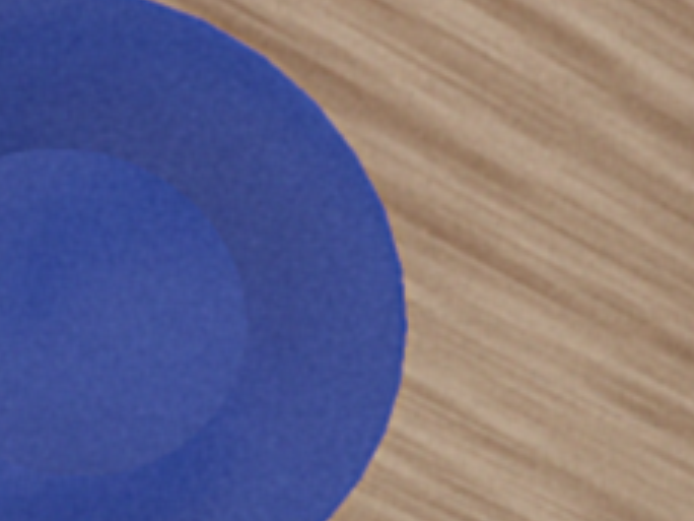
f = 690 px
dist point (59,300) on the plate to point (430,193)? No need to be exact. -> Roughly 3 in
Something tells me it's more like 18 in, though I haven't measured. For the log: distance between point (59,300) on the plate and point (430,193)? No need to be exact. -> Roughly 3 in
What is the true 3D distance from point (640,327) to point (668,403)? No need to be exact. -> Roughly 1 in
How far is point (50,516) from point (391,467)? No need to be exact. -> Roughly 3 in
